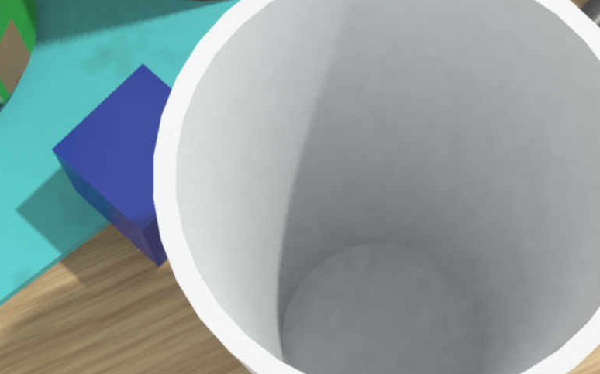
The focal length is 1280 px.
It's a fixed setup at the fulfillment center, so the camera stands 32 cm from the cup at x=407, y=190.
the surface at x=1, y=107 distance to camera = 37 cm.
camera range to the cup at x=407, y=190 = 32 cm.
